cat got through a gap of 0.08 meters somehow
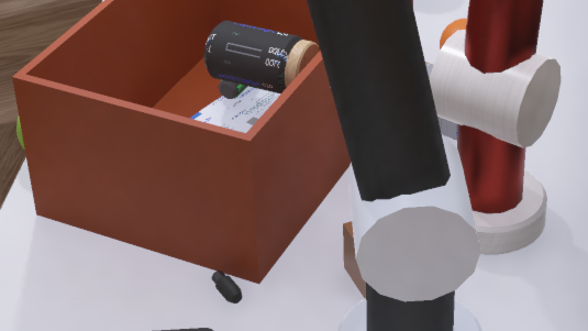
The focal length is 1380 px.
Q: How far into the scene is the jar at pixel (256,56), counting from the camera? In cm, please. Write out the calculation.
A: Real span ≈ 6.1 cm
Edge pixels: (253, 87), (266, 29)
Span in pixels = √((266 − 253)² + (87 − 29)²) = 59 px
Depth = focal length × real span ÷ span in pixels = 1380 × 6.1 ÷ 59 = 142.7 cm
